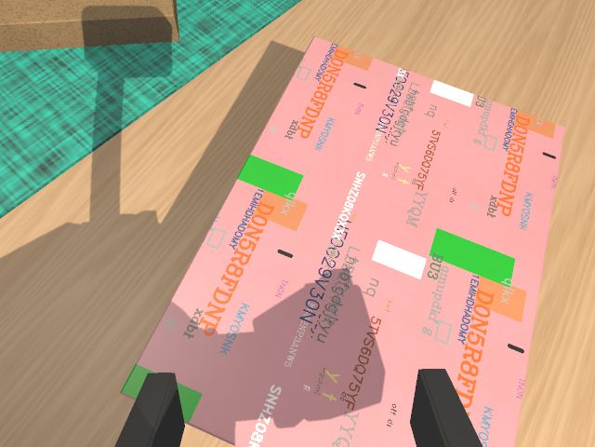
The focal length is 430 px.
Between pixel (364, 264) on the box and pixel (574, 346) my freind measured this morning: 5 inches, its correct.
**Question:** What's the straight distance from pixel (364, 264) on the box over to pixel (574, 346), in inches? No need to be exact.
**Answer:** 5 inches

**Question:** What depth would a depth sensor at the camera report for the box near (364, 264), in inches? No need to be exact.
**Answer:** About 6 inches

